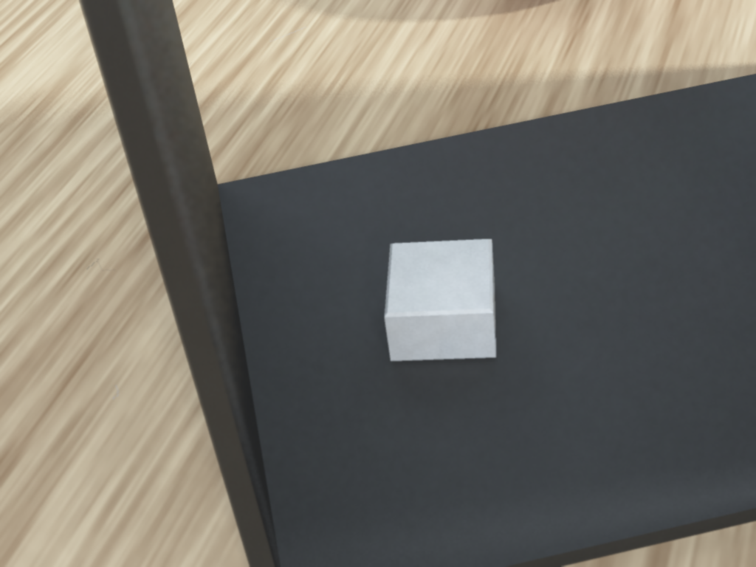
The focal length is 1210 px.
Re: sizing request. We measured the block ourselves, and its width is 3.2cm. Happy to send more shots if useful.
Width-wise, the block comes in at 3.2cm.
